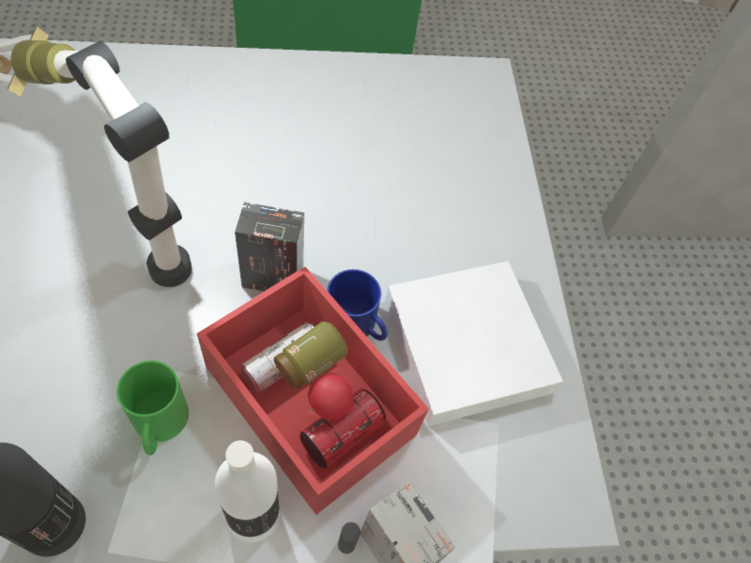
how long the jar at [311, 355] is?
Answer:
10.2 cm
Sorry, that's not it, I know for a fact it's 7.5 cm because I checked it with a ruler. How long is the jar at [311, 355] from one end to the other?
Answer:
7.5 cm
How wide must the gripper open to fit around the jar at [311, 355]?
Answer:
4.4 cm
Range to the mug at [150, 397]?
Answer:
80.2 cm
